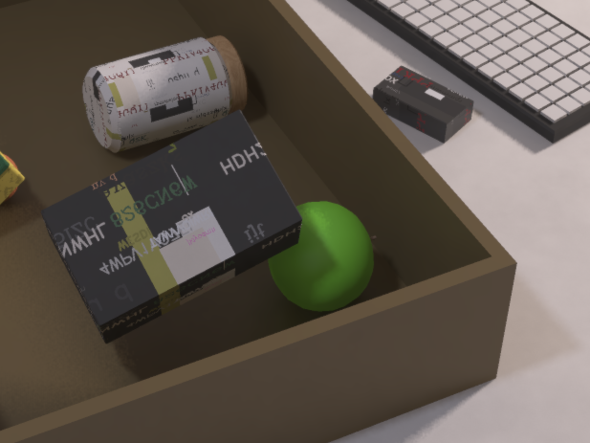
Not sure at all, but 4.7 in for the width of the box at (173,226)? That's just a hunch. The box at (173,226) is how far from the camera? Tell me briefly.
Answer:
The camera is 47.1 in from the box at (173,226).
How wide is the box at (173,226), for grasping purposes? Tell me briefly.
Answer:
It measures about 4.2 in.
